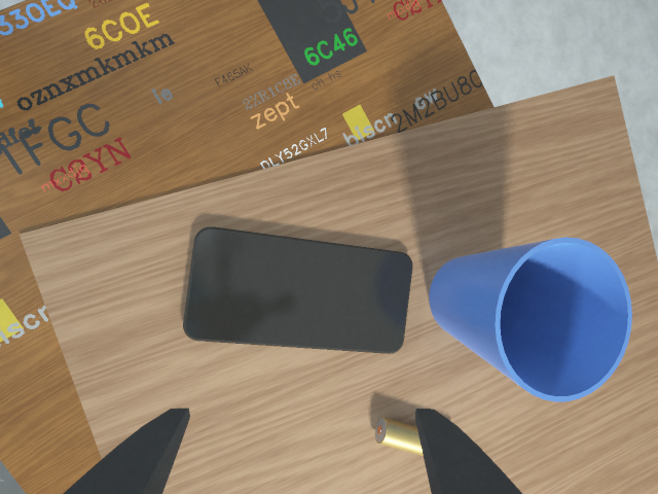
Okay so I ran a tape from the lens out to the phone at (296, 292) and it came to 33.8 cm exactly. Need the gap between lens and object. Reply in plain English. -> The stated value is 33.8 cm.
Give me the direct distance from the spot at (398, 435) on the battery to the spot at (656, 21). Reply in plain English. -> It comes to 198.1 cm.
